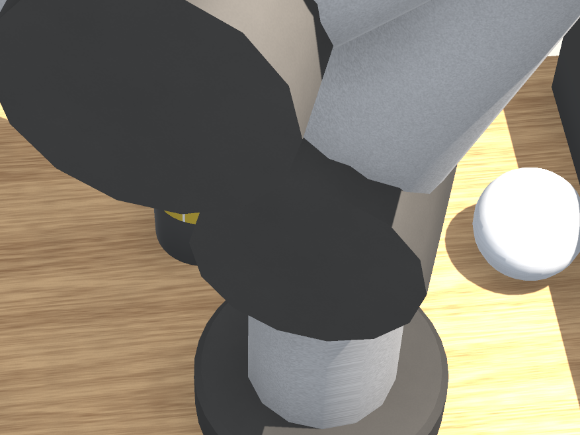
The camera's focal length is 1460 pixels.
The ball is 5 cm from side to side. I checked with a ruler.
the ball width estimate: 5 cm.
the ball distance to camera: 64 cm.
